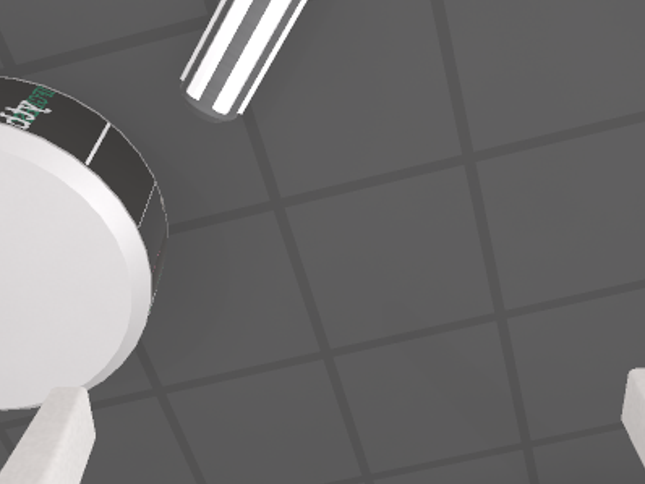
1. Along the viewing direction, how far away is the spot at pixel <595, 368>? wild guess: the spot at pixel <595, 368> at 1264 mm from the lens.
Around 266 mm.
